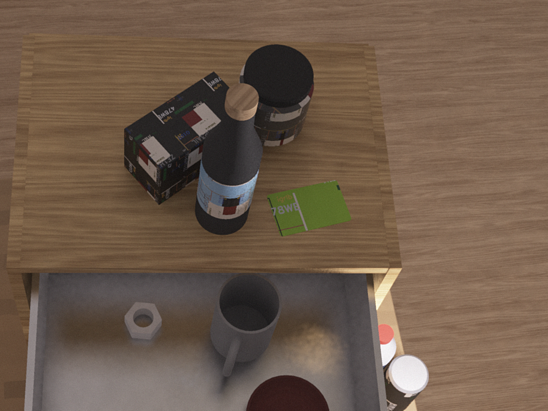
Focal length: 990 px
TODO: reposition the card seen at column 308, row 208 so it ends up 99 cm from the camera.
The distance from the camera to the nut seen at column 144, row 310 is 119.6 cm.
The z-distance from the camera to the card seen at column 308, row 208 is 113 cm.
